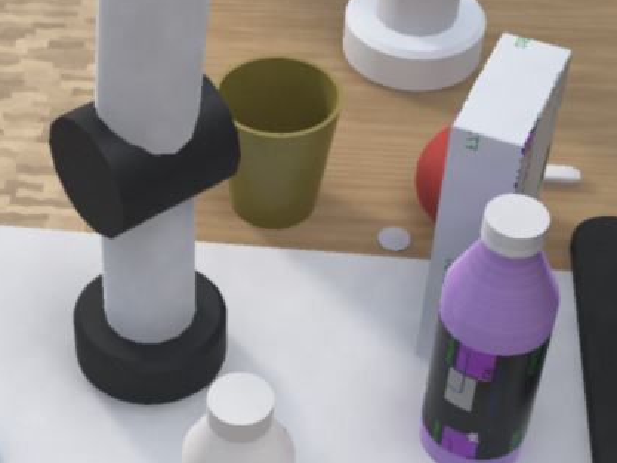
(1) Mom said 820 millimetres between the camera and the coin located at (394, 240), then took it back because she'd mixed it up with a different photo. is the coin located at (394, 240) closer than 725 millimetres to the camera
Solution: no
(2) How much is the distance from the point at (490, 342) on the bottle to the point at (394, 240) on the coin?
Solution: approx. 208 millimetres
